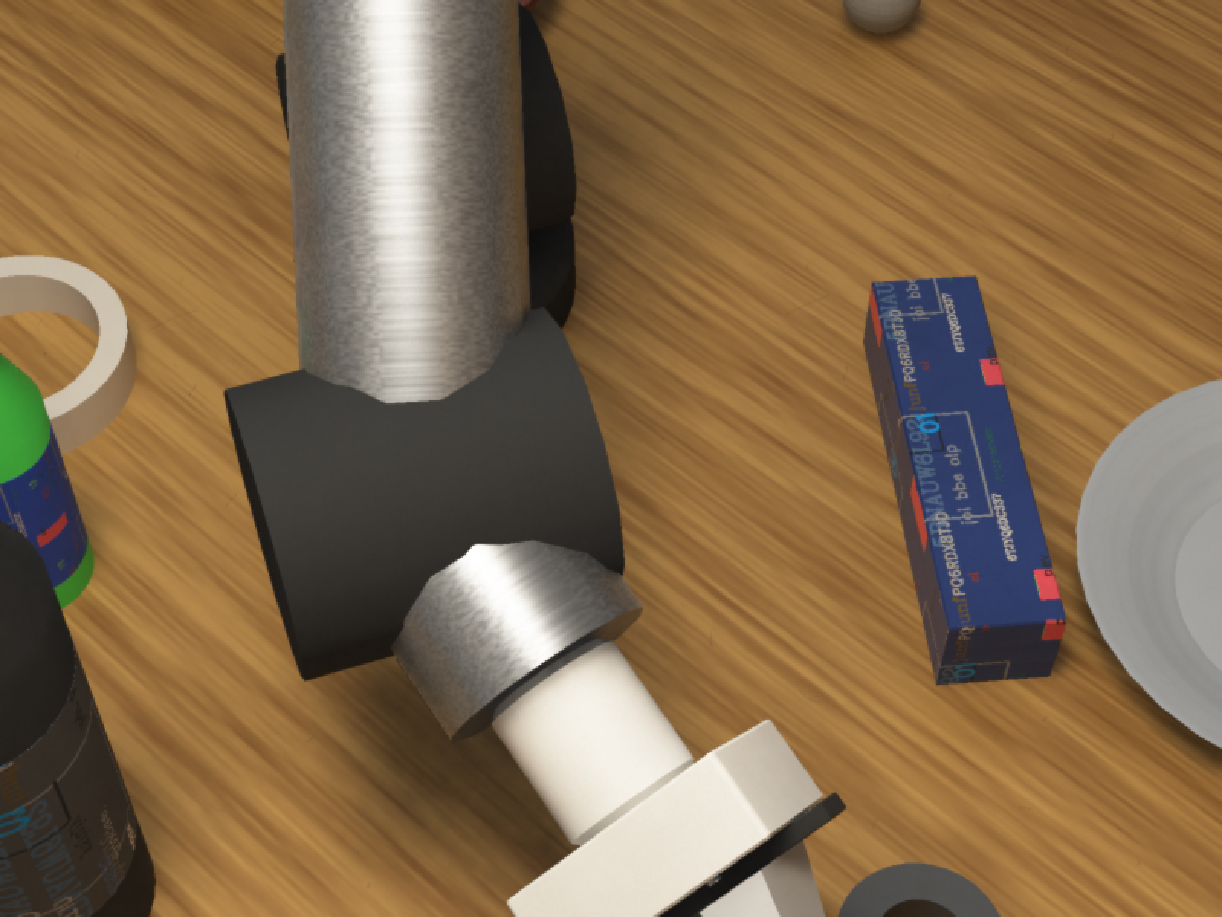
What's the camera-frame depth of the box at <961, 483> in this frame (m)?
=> 0.85 m
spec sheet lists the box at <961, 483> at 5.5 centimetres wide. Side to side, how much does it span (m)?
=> 0.055 m
